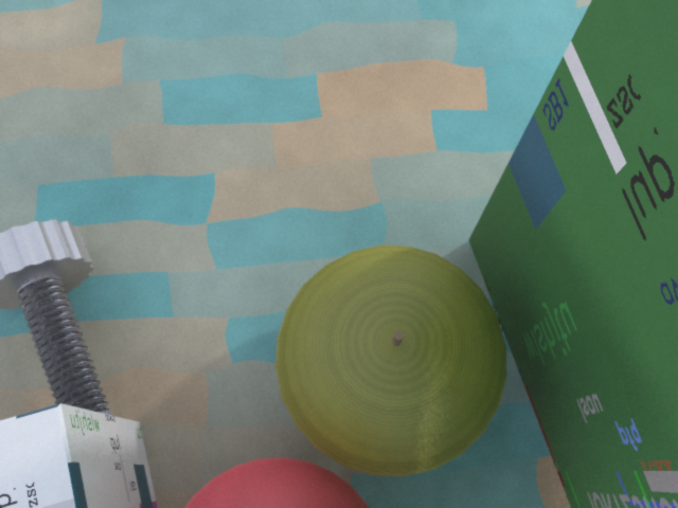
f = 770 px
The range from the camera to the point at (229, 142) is 0.3m.
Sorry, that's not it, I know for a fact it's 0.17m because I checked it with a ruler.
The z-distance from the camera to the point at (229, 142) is 0.17m.
